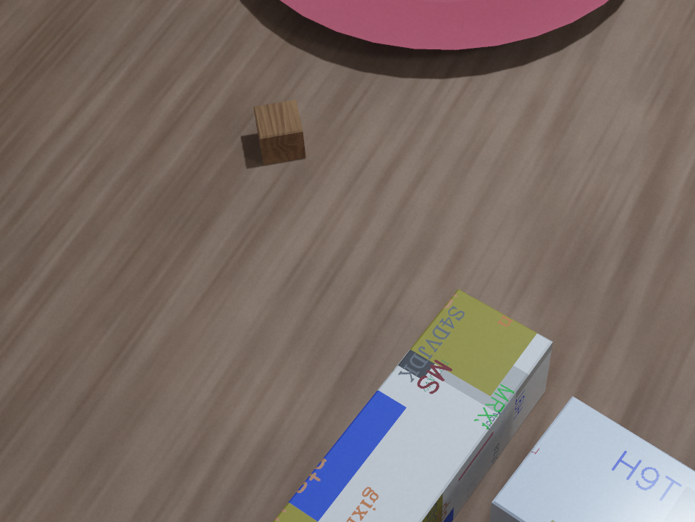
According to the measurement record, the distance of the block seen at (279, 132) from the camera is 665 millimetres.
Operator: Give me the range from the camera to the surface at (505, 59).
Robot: The depth is 718 millimetres.
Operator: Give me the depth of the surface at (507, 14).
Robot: The camera is 719 millimetres from the surface at (507, 14).
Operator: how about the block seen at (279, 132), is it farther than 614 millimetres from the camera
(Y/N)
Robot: Y
